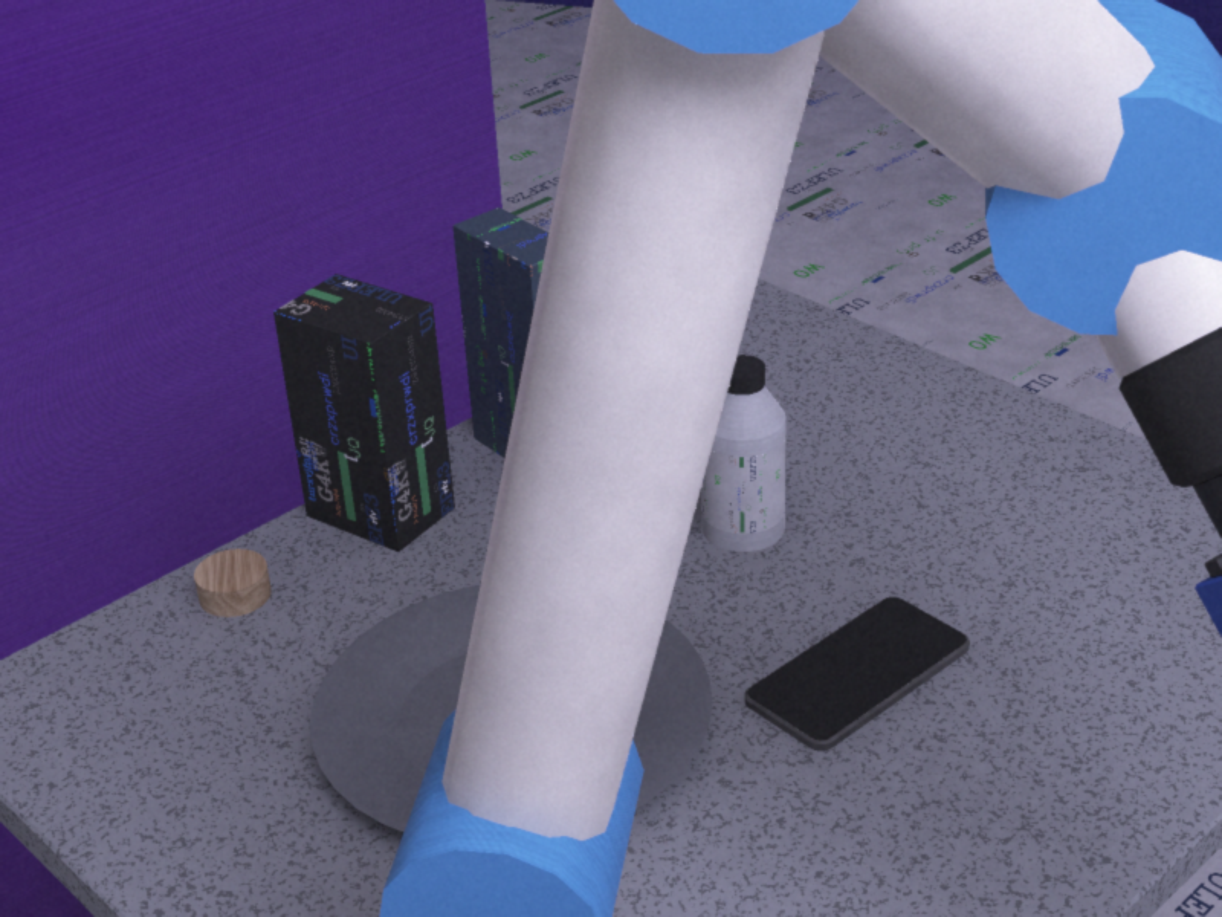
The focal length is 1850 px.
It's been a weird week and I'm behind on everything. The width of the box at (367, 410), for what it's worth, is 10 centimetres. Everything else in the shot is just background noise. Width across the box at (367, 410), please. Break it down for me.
Real size ≈ 10.0 cm (given)
So the width is 10.0 cm.
